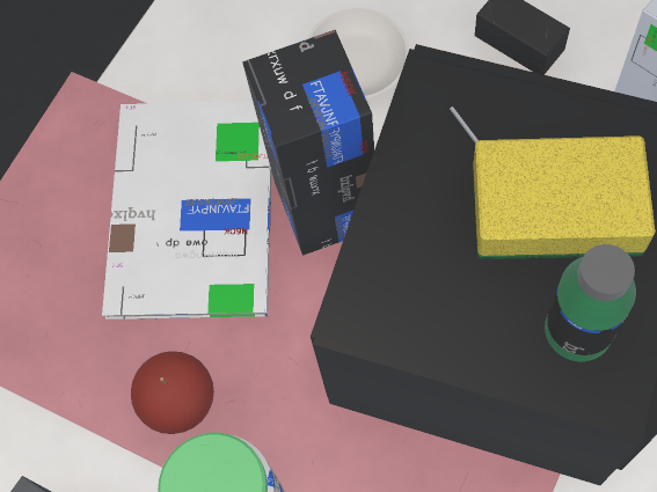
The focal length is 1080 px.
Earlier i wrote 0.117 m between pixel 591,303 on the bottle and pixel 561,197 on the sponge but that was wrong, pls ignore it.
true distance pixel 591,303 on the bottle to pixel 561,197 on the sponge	0.108 m
